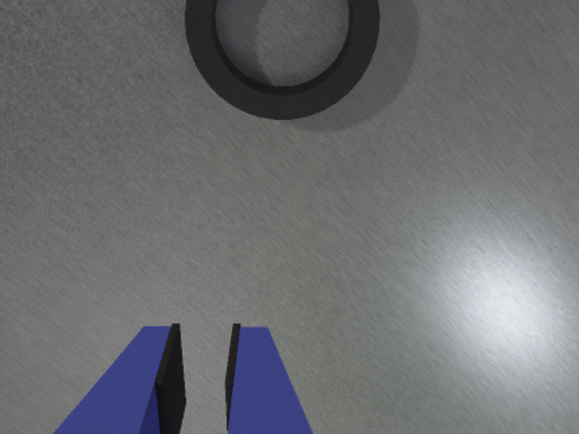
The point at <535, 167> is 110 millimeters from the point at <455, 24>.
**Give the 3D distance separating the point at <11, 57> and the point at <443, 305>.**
~333 millimeters

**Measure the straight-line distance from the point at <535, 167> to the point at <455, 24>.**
110 millimeters

